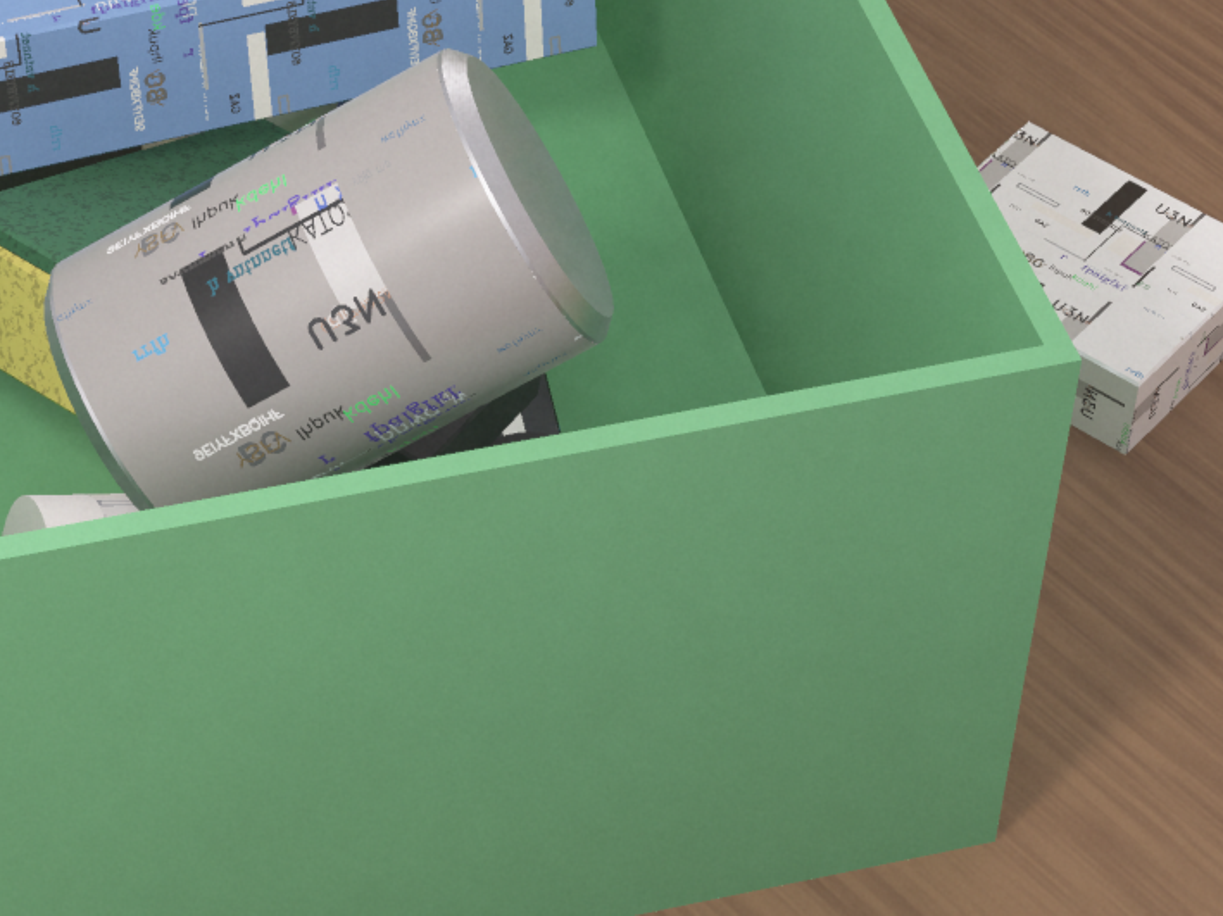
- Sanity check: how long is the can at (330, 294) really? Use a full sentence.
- The overall length of the can at (330, 294) works out to 4.8 inches.
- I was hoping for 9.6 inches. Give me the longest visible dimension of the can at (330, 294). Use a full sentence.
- Along its longest axis, the can at (330, 294) measures 4.8 inches.
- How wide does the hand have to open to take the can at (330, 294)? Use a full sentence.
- The span of the can at (330, 294) from edge to edge is 2.9 inches.
